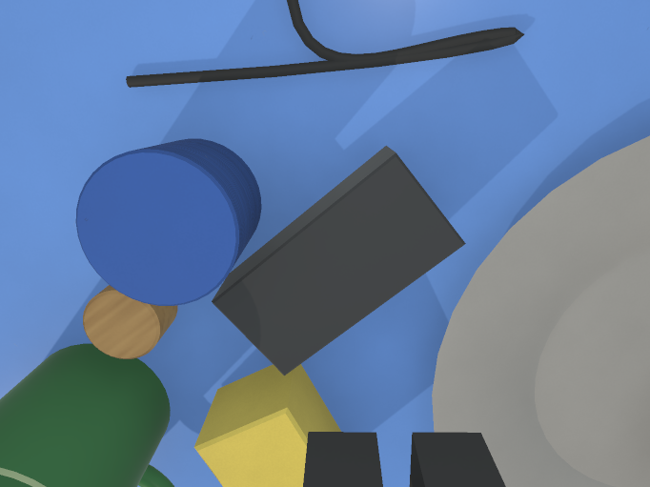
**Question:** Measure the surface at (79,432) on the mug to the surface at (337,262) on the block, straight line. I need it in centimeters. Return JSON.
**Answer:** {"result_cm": 12}

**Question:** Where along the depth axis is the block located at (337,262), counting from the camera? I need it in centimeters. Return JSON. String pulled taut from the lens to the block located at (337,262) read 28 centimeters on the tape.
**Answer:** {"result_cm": 28}

